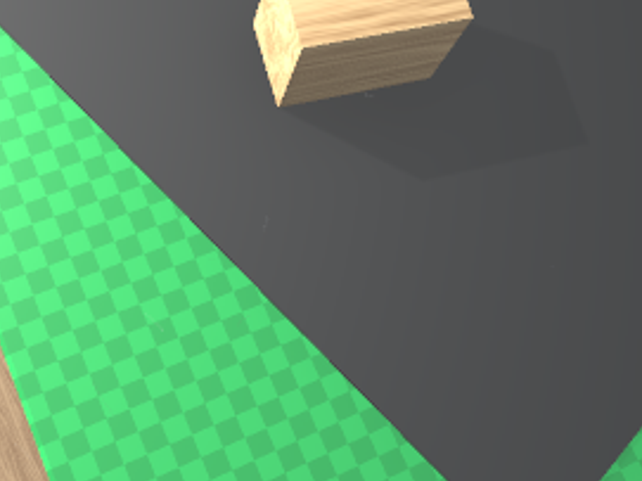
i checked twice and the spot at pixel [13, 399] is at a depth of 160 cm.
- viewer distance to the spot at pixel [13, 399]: 160 cm
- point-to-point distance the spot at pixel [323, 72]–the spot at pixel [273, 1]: 4 cm
